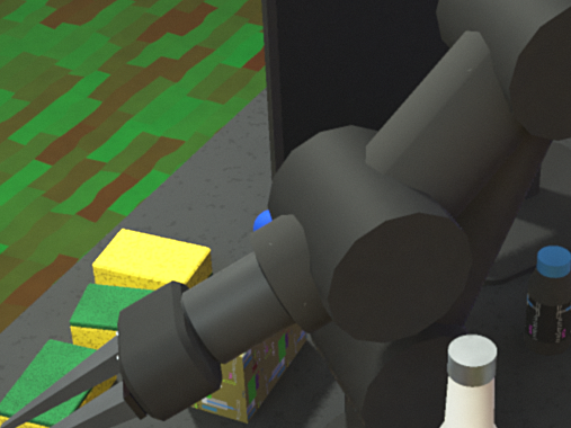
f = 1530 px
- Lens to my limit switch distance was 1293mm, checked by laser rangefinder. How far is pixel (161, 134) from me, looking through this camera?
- About 3099mm
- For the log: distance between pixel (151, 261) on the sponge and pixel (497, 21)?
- About 549mm
